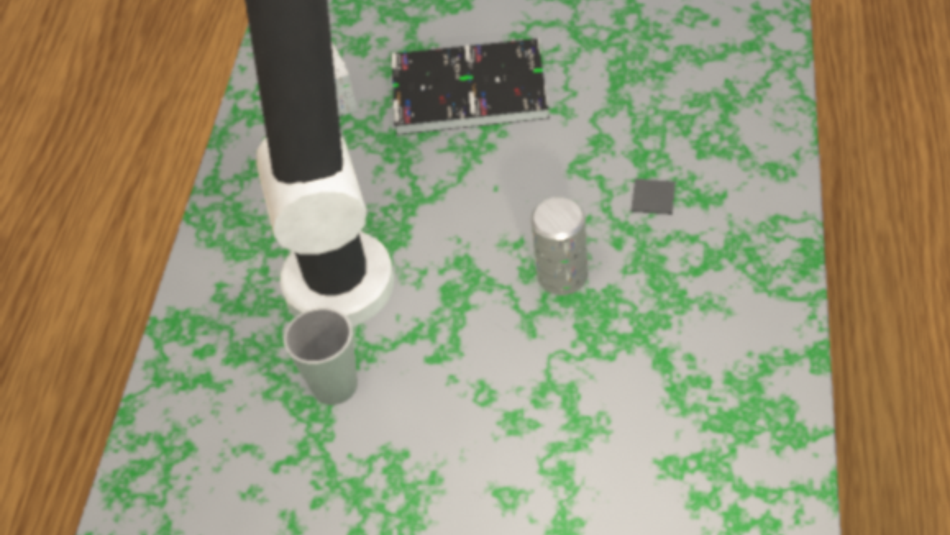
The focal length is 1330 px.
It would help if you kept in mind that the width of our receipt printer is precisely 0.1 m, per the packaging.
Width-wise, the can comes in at 0.07 m.
